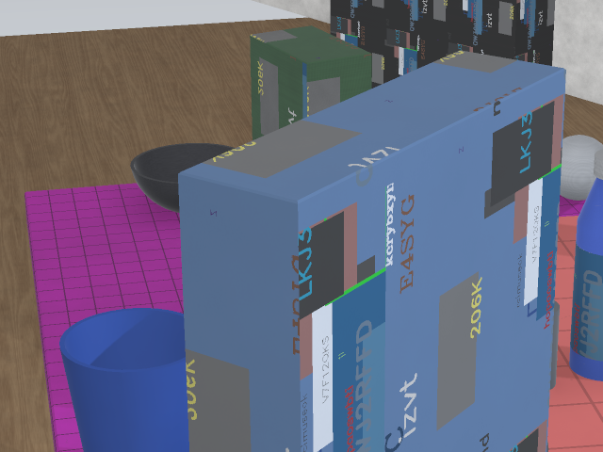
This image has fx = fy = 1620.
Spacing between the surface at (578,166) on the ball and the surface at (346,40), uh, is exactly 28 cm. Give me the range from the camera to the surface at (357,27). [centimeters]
It's 171.5 cm away.
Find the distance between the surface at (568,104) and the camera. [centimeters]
The depth is 587.3 cm.
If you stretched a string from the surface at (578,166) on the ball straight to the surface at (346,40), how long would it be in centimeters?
I get 28 cm.
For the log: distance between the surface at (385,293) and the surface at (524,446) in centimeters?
Straight line: 20.6 cm.
